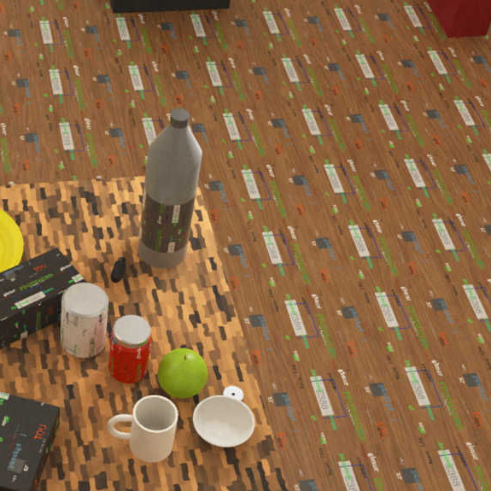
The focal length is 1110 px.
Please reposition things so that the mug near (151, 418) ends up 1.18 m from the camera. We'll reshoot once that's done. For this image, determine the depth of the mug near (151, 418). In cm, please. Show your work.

Physical span: about 9.2 cm
Edges: (130, 446), (172, 403)
Span in pixels = sqrt((172 - 130)^2 + (446 - 403)^2) = 60 px
Depth = focal length * physical span / span in pixels = 1110 * 9.2 / 60 = 170.2 cm
